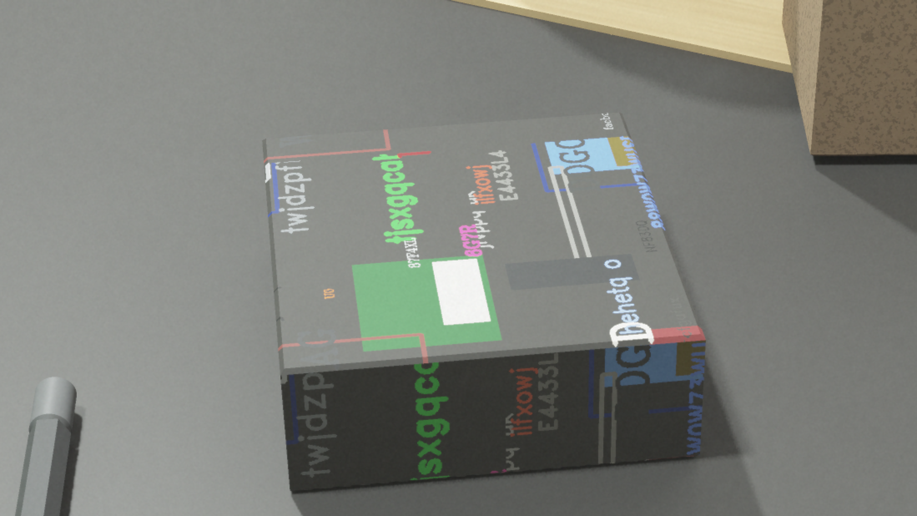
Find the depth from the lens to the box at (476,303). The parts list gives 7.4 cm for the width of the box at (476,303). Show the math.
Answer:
Actual size ≈ 7.4 cm, as given
Opposite edges: (276, 315), (683, 281)
Apparent size = √((683 - 276)² + (315 - 281)²) = 408 px
Focal length ≈ 2140 px
Distance from the camera = focal length × actual size / apparent size = 2140 × 7.4 / 408 = 38.8 cm
